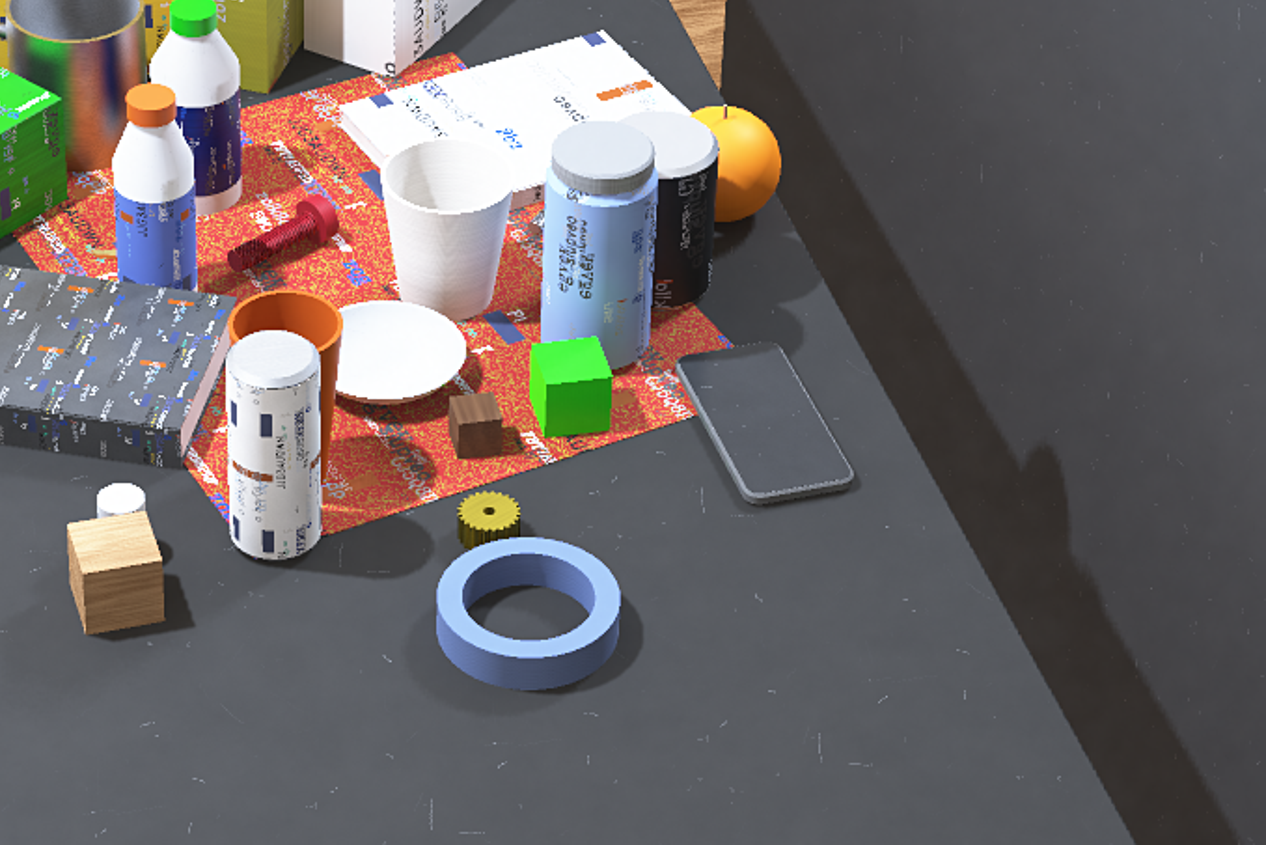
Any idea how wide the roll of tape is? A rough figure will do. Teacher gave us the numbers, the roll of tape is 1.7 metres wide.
That 1.7 metres doesn't fit this picture. I'd estimate 0.1 metres.

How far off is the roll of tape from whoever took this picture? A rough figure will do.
2.1 metres from the camera.

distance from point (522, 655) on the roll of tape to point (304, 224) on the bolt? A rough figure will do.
I'd say 0.4 metres.

